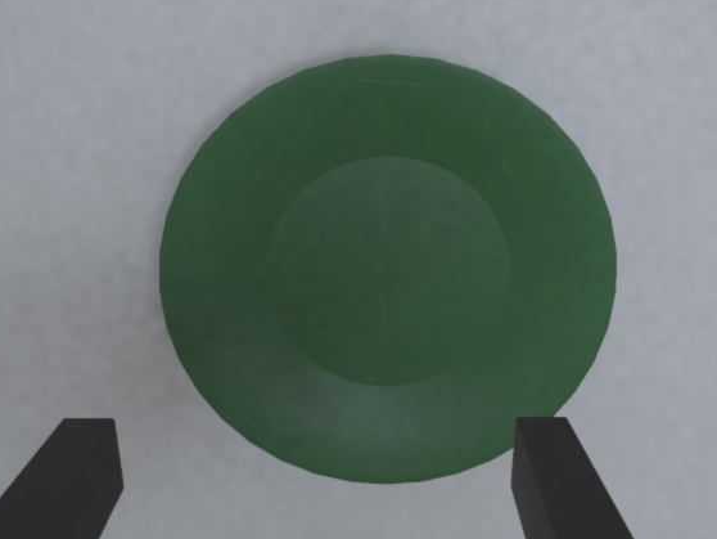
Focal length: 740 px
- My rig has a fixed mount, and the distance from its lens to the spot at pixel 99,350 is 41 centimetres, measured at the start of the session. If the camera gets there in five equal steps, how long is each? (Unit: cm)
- That comes to 8.2 centimetres.
